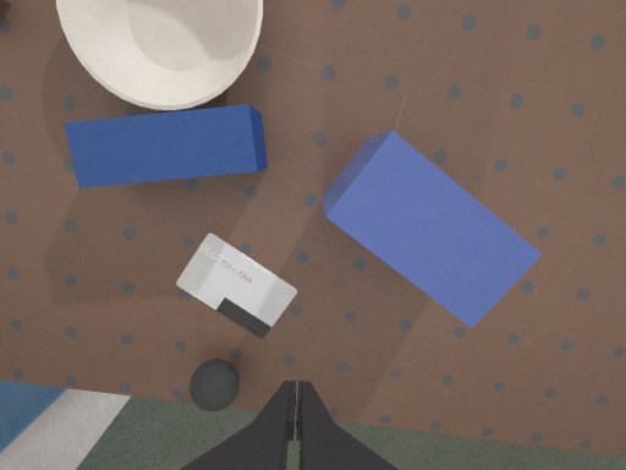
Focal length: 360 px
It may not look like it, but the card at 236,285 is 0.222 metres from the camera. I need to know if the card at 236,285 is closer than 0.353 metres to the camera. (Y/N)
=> Y
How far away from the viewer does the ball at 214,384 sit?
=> 0.207 metres
